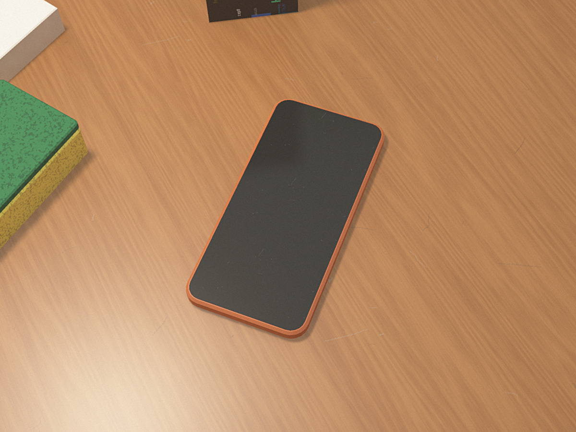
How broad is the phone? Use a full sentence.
The width of the phone is 7.4cm.
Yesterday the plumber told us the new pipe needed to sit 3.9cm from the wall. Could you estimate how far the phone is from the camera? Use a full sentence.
Seen from the camera, the phone lies at a depth of 55.6cm.
